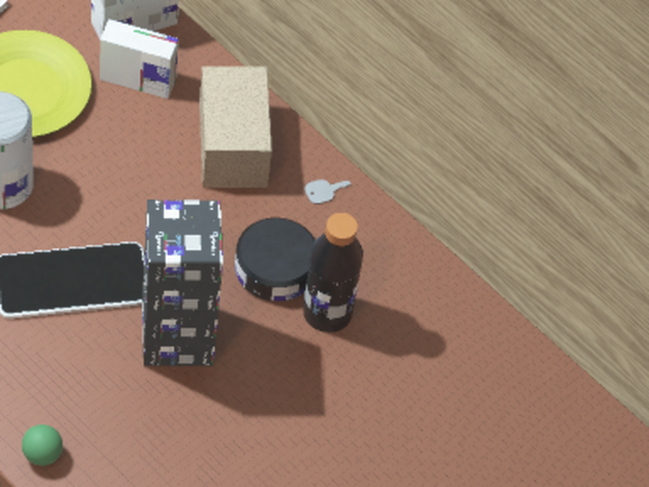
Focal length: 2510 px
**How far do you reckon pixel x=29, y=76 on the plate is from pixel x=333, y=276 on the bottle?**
1.5 ft

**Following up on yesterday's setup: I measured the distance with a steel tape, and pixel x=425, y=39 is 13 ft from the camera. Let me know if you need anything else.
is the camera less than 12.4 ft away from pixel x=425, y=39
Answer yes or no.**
no

